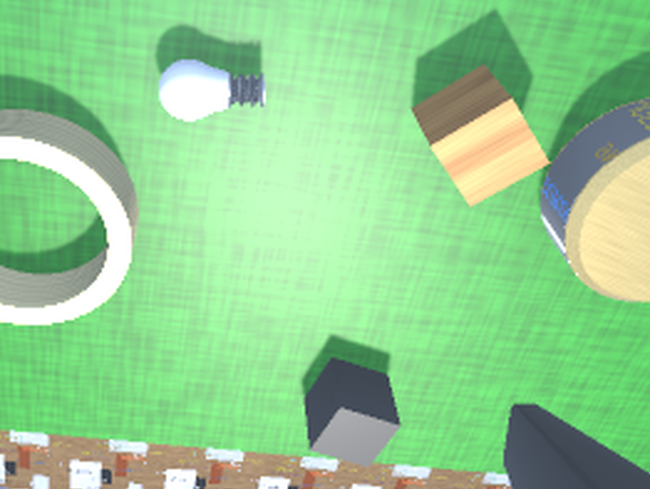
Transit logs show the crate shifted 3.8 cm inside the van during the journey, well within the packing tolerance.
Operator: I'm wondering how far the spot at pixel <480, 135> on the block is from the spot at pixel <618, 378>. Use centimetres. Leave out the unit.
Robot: 19.9
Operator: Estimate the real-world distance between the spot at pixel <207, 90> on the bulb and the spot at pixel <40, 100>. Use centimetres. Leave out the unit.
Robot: 7.3
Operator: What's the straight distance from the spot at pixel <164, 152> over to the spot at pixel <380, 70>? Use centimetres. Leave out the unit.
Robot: 9.6
